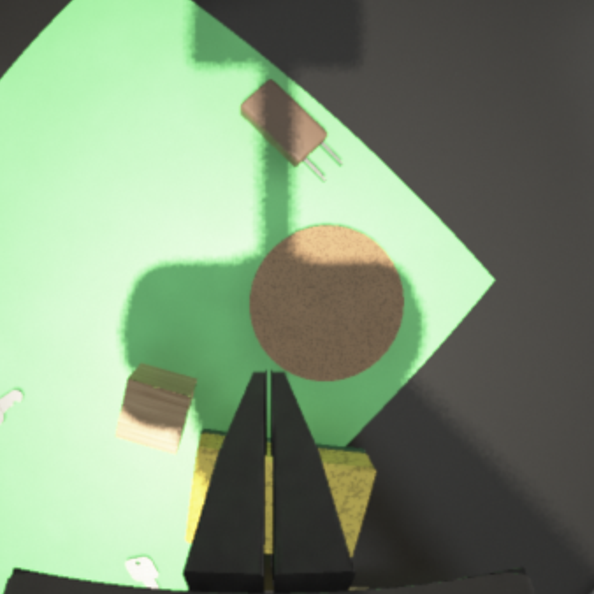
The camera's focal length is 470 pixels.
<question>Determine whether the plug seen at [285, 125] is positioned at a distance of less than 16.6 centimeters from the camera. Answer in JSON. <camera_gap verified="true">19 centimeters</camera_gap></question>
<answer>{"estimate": false}</answer>
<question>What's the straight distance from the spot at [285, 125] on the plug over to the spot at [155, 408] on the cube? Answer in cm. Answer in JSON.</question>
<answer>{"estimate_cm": 12.9}</answer>
